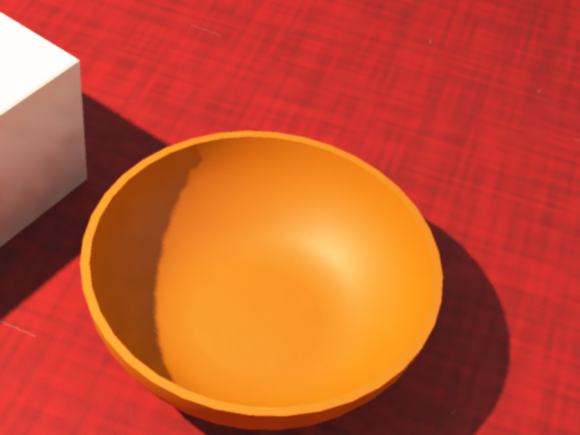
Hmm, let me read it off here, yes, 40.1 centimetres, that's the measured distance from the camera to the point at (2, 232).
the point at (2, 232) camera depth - 40.1 centimetres.
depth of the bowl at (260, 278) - 40.4 centimetres.
